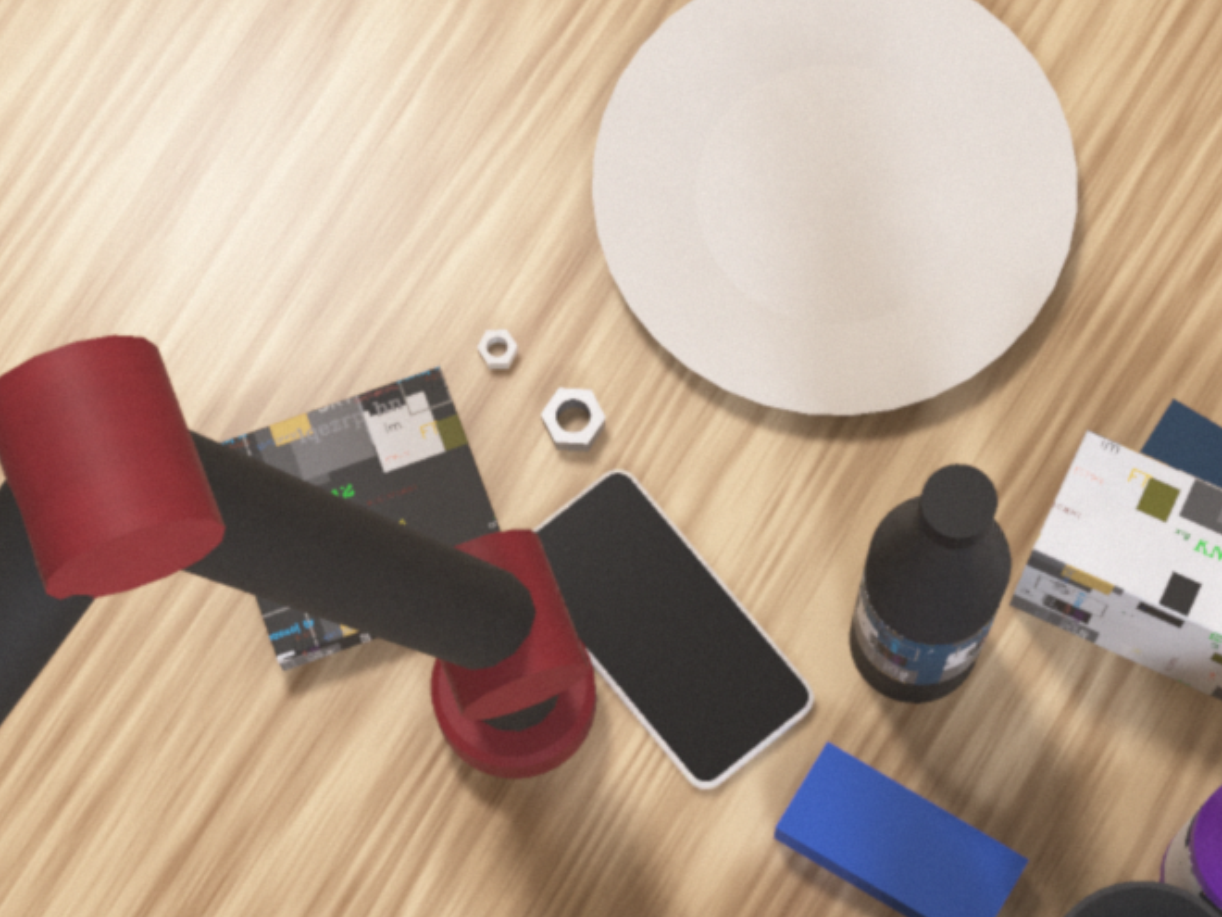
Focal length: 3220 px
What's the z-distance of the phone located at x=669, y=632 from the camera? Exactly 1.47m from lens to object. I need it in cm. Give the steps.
Distance = 147.0 cm, as given
So the depth is 147.0 cm.
